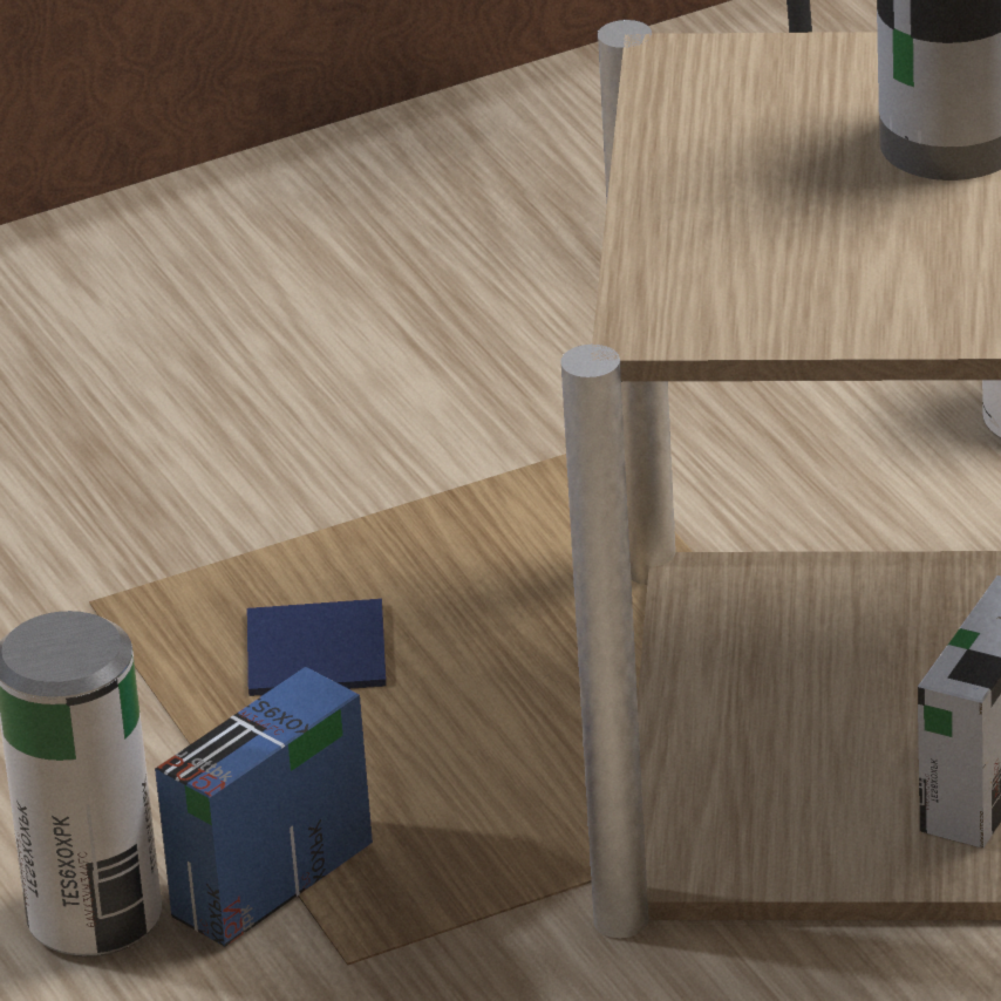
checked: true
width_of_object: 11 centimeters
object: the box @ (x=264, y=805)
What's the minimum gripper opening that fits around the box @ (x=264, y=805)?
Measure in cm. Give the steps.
True span = 11.0 cm (given)
Answer: 11.0 cm
